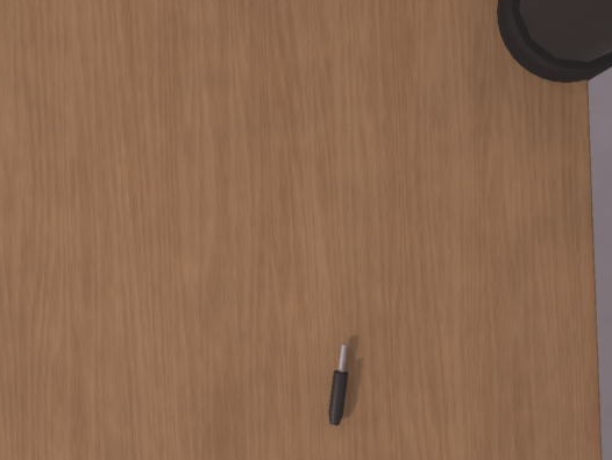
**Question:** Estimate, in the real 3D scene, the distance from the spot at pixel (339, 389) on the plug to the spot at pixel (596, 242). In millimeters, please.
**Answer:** 980 mm.

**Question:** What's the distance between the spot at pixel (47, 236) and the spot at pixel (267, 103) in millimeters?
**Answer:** 165 mm.

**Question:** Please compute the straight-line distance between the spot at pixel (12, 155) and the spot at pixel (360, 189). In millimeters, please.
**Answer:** 224 mm.

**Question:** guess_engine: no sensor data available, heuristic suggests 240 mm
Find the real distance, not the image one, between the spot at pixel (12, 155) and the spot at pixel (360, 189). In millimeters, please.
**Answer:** 224 mm.

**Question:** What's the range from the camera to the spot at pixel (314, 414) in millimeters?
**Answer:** 391 mm.

